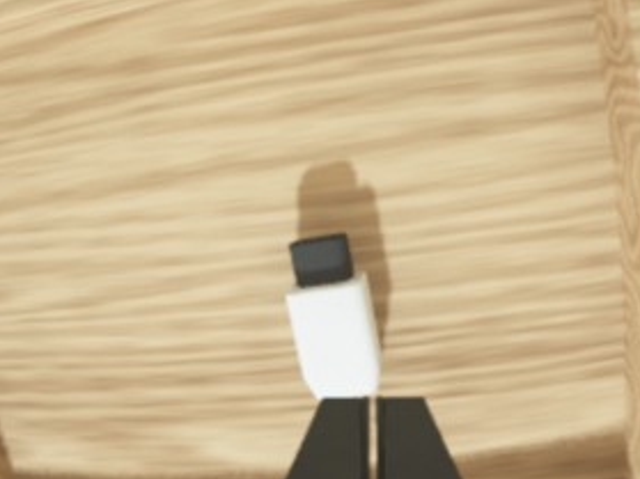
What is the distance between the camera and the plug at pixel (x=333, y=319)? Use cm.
Close to 15.6 centimeters.
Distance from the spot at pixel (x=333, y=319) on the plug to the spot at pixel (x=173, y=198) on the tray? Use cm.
Straight line: 5.4 centimeters.
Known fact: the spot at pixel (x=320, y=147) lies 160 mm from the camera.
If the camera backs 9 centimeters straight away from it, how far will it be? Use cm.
That comes to 25 centimeters.
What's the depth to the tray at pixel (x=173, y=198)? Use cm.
Depth: 16.8 centimeters.
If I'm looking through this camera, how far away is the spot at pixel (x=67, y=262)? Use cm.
17.6 centimeters from the camera.
